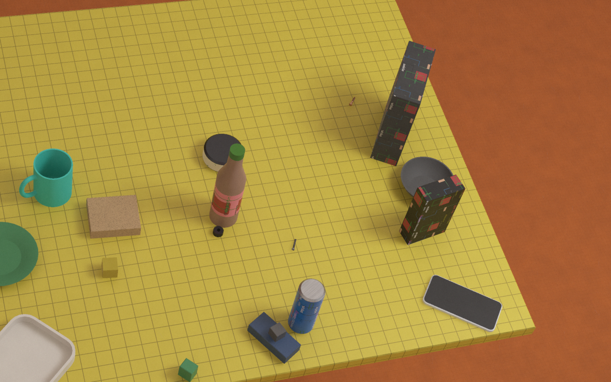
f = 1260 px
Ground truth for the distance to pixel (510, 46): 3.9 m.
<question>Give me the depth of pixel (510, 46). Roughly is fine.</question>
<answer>3.9 m</answer>
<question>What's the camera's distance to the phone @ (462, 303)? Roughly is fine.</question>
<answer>about 2.4 m</answer>
